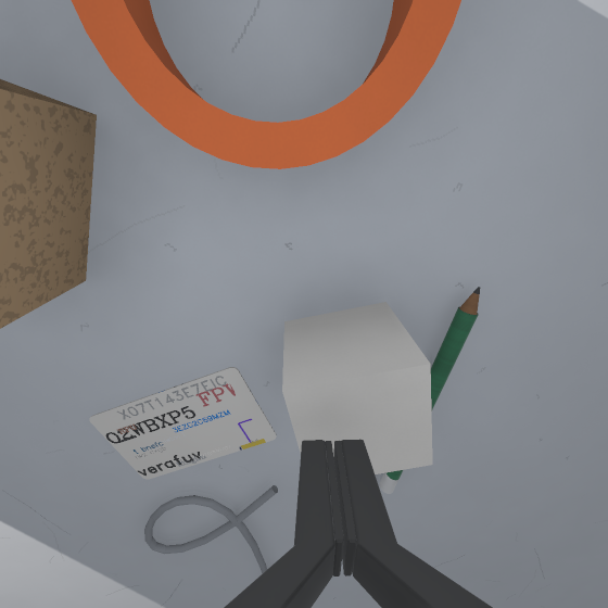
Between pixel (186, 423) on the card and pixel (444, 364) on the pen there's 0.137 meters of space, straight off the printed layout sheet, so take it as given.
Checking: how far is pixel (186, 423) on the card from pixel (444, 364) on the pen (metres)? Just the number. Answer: 0.137
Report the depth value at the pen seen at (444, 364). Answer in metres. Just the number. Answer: 0.144
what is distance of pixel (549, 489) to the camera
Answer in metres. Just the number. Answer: 0.201
